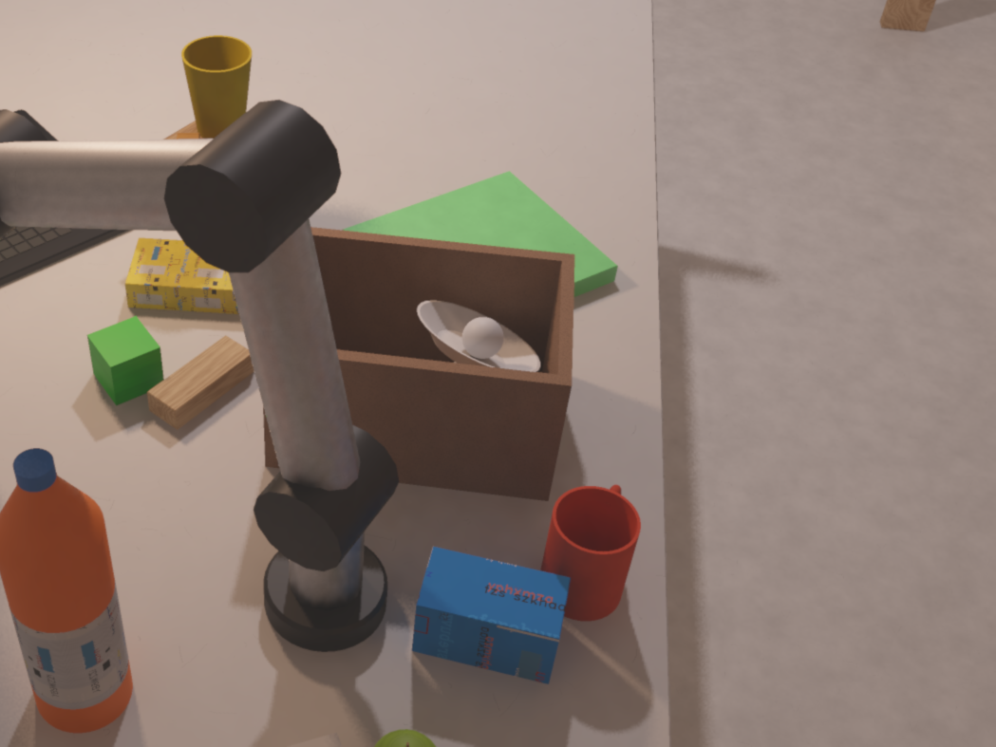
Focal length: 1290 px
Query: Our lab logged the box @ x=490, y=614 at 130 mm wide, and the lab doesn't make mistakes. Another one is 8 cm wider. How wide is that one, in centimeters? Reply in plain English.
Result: That comes to 21 cm.
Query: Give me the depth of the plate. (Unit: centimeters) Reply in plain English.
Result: It's 136.9 cm away.
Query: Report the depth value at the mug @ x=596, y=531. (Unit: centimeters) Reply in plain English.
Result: 127.3 cm from the camera.
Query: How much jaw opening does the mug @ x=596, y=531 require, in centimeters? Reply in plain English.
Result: 8 cm wide.
